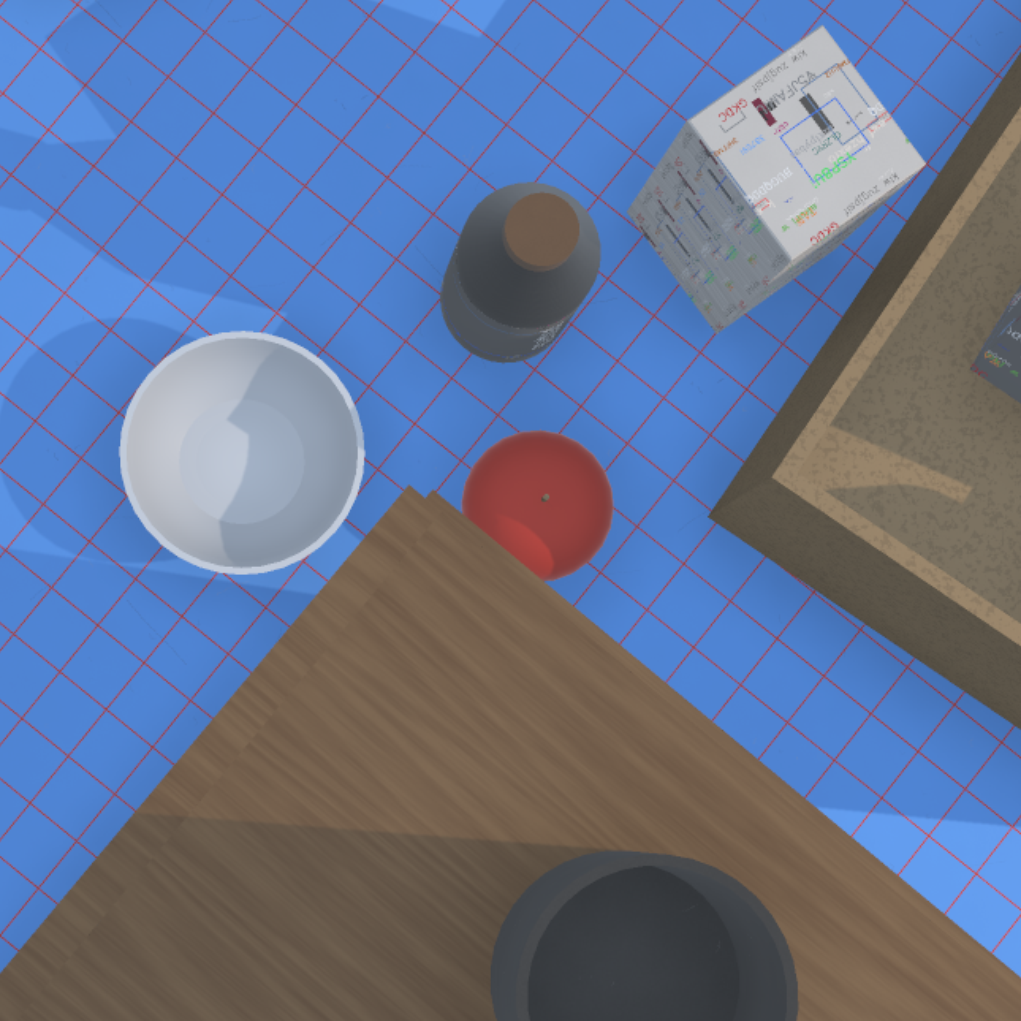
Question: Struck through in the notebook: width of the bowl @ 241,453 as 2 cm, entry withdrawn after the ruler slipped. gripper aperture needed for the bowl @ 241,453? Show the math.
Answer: Distance ≈ 139.7 cm
Endpoints: (121, 452), (363, 452)
Size in pixels = 363 - 121 = 242 px
Focal length ≈ 3160 px
Physical size = distance · size in pixels / focal length = 139.7 · 242 / 3160 = 10.7 cm
